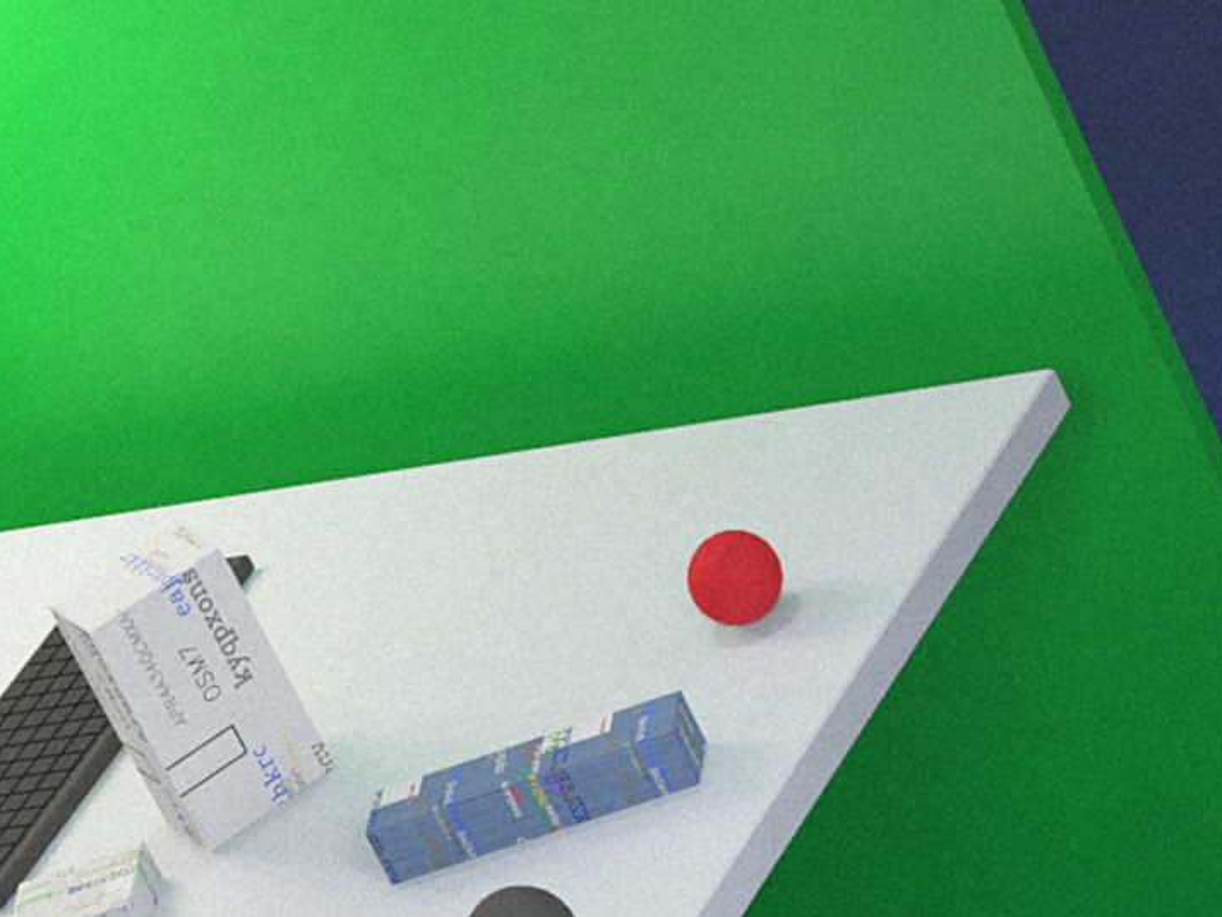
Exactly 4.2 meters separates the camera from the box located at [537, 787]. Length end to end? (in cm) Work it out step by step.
Distance = 420.0 cm (given)
Edge pixels: (370, 843), (702, 733)
Size in the image = sqrt((702 - 370)^2 + (843 - 733)^2) = 350 px
Focal length ≈ 6900 px
True size = distance * size in the image / focal length = 420.0 * 350 / 6900 = 21.3 cm
